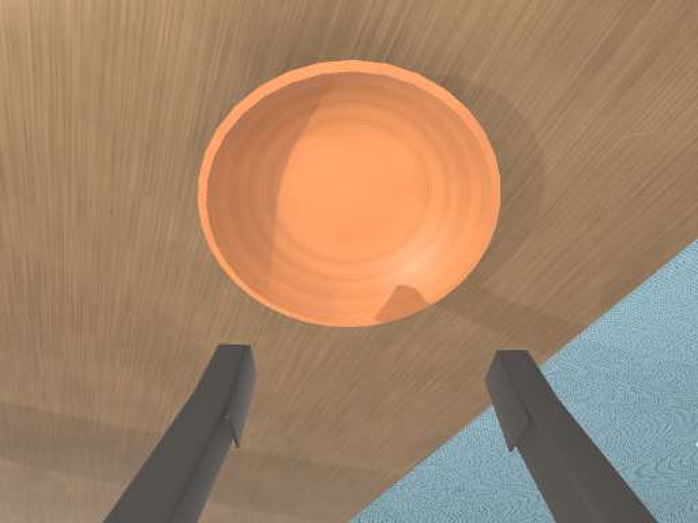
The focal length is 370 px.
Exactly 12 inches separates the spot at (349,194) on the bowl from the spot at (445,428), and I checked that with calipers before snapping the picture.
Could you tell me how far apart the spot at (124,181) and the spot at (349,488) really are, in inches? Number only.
18.3
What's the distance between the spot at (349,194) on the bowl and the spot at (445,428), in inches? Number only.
12
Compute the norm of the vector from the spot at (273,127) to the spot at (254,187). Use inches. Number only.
1.5
